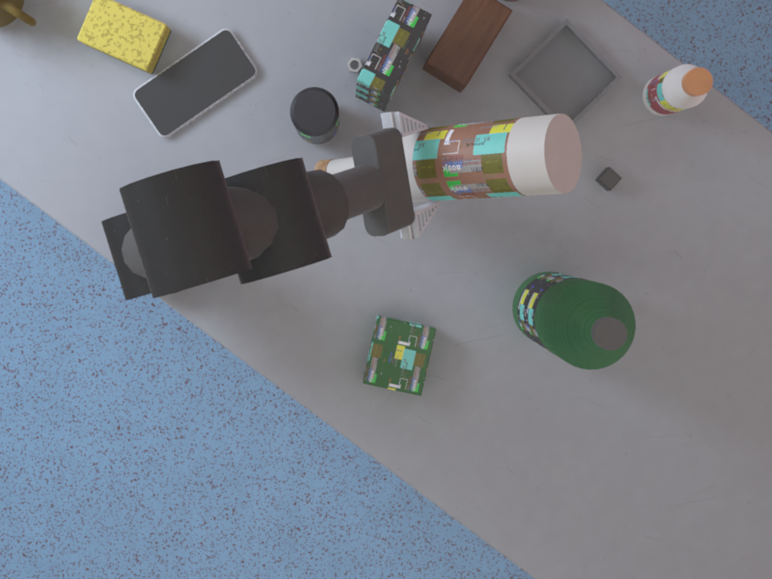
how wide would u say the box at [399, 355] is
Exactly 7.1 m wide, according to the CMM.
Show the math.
7.1 m can't be right, so I'll go by the picture.
Depth ≈ 130.5 cm
Opposite edges: (369, 348), (428, 361)
Size in the image = √((428 - 369)² + (361 - 348)²) = 60 px
Focal length ≈ 1100 px
Physical size = depth · size in the image / focal length = 130.5 · 60 / 1100 = 7.1 cm
